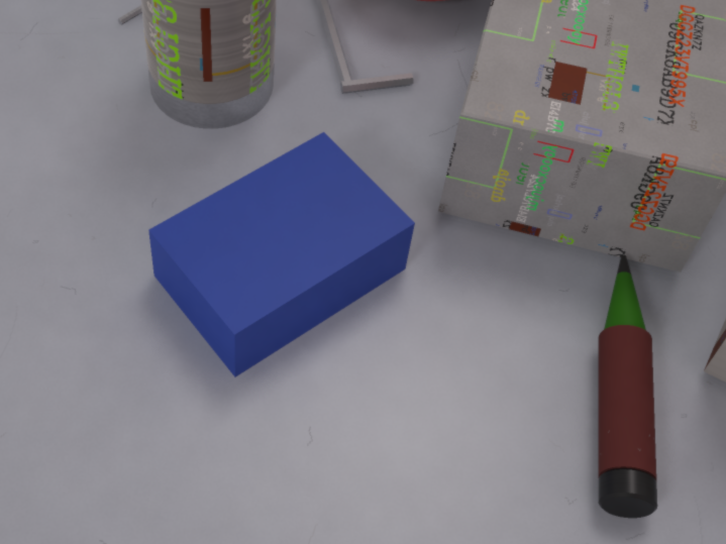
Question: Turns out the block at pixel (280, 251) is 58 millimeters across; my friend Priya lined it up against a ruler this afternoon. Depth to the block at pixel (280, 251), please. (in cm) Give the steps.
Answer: Physical size ≈ 5.8 cm (as stated)
Opposite edges: (239, 178), (328, 317)
Size in pixels = sqrt((328 - 239)^2 + (317 - 178)^2) = 165 px
Focal length ≈ 1110 px
Depth = focal length * physical size / size in pixels = 1110 * 5.8 / 165 = 39.0 cm
